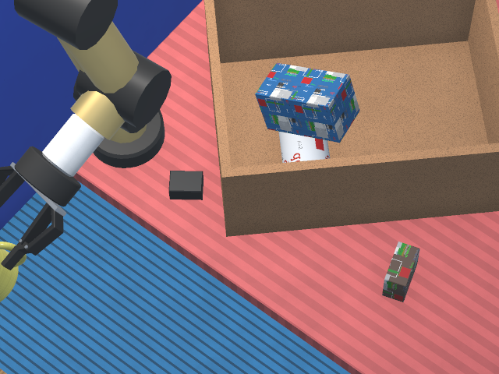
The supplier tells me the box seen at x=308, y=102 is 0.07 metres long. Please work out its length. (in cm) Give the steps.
True size ≈ 7.0 cm, as given
There's nothing to calculate: the length is 7.0 cm.
